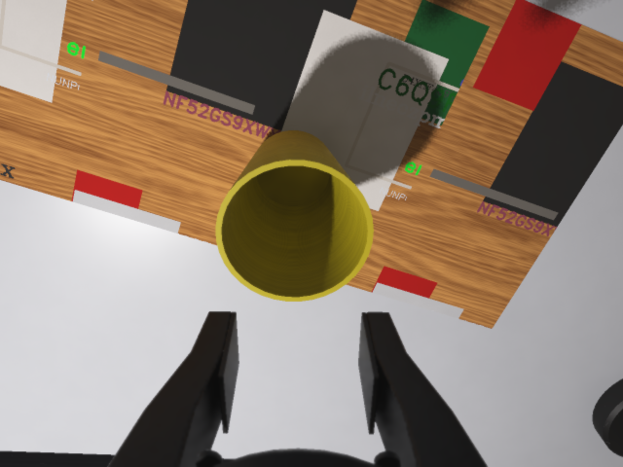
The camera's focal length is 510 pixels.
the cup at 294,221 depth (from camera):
13 inches
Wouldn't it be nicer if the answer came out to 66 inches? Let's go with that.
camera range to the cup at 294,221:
13 inches
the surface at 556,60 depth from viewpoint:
13 inches
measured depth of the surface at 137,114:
13 inches
